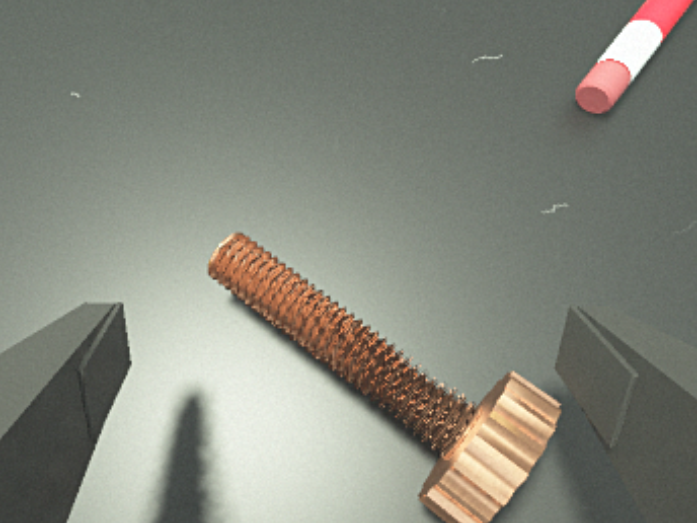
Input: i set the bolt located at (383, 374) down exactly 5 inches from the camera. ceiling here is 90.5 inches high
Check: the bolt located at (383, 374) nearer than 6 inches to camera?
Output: Yes.
